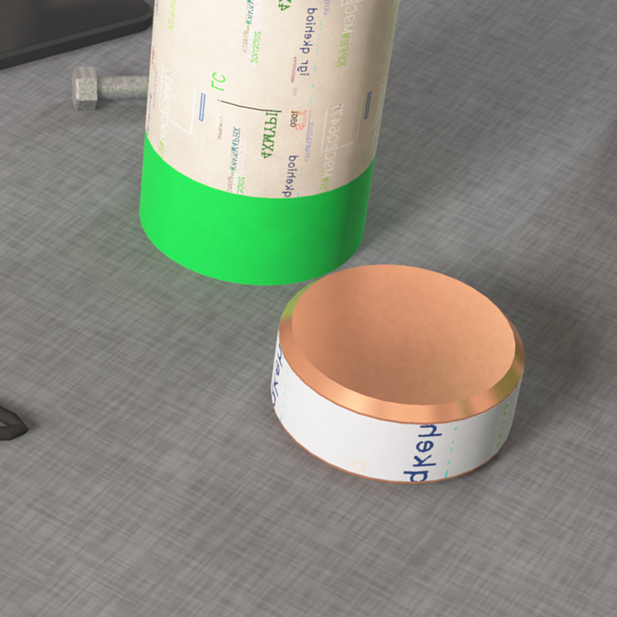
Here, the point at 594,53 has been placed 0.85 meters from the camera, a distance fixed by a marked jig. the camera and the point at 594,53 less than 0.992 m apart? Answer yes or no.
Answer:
Yes.
